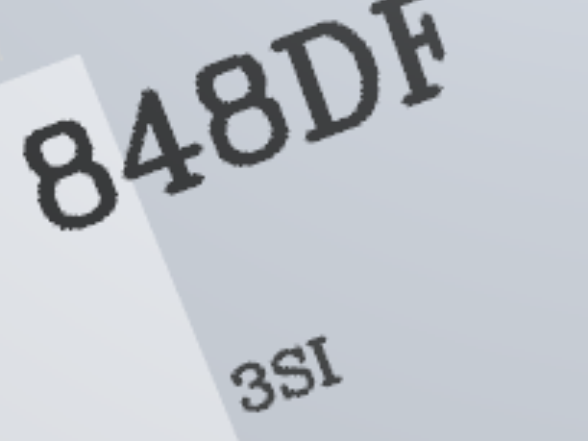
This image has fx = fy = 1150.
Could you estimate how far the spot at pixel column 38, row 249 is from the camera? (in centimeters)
Around 17.1 centimeters.
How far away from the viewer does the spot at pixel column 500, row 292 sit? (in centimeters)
Roughly 17.3 centimeters.
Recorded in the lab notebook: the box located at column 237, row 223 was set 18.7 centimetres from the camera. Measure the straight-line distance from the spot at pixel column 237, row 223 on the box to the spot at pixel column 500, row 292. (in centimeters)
Straight line: 4.5 centimeters.
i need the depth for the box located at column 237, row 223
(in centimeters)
I'll go with the given 18.7 centimeters.
